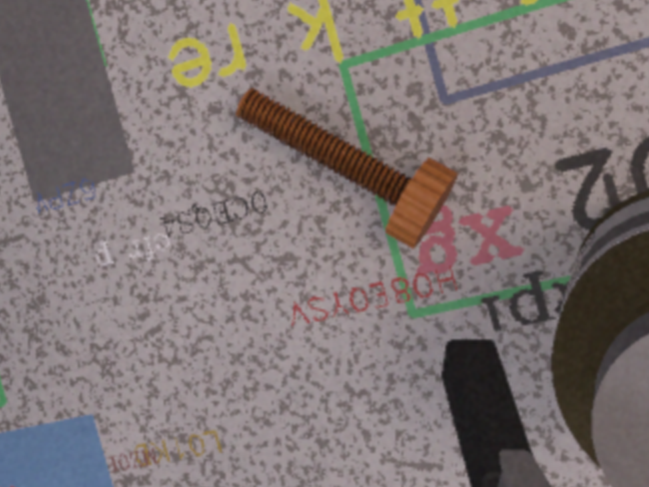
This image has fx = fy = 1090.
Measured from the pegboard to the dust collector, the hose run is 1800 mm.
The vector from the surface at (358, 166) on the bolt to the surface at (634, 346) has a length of 103 mm.
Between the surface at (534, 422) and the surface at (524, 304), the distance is 27 mm.
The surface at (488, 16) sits 239 mm from the camera.
